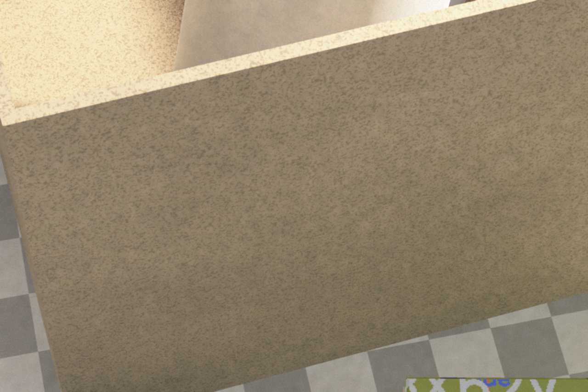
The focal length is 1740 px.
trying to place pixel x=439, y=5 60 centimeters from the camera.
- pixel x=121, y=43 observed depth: 69.4 centimeters
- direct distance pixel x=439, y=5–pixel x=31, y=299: 19.1 centimeters
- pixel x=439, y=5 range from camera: 57.3 centimeters
